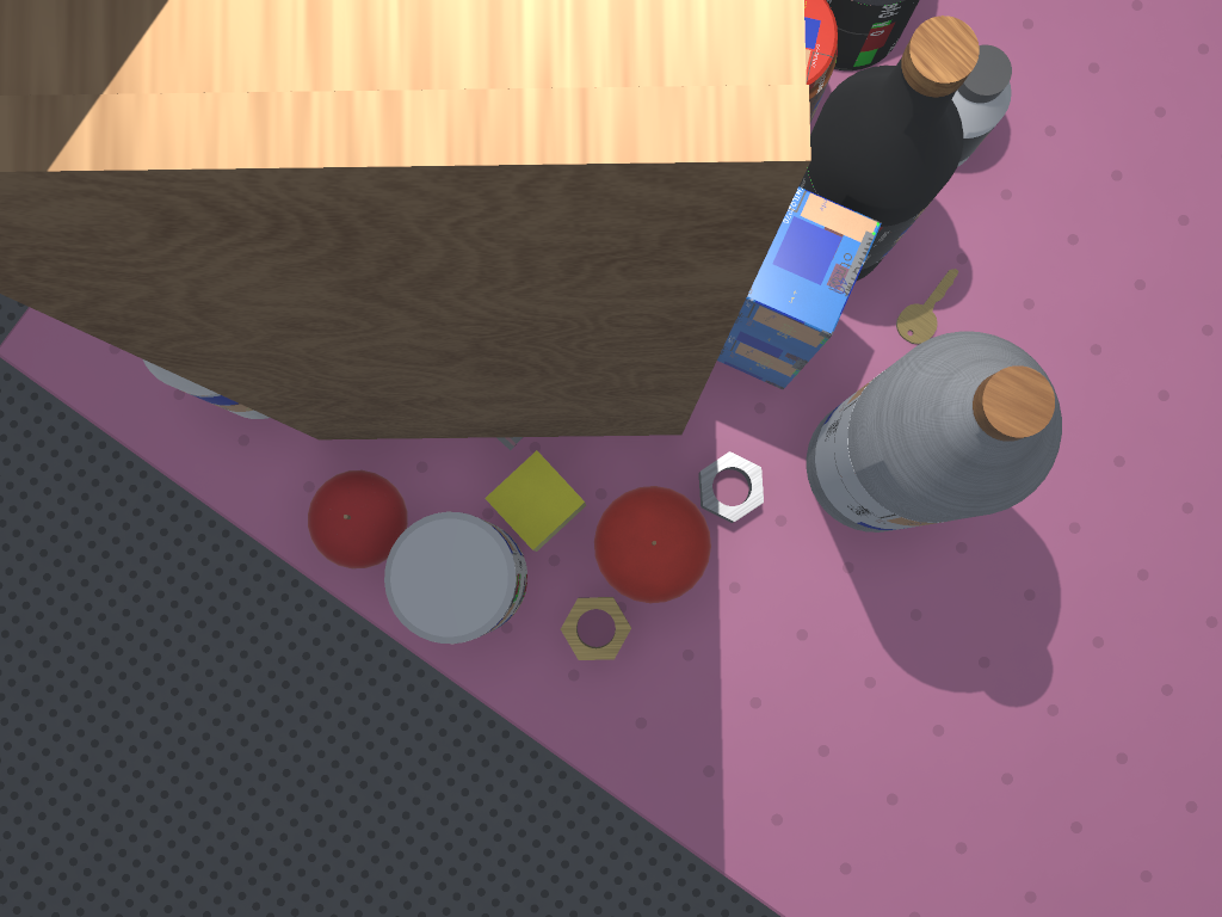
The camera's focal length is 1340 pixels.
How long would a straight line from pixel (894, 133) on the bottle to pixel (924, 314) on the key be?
24.5 cm
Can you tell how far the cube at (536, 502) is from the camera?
81.9 cm
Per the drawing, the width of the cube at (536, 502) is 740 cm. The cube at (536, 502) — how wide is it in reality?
I think there's been a mix-up: it looks like 4.2 cm, not 740 cm.
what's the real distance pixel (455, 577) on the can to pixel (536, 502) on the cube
9.1 cm
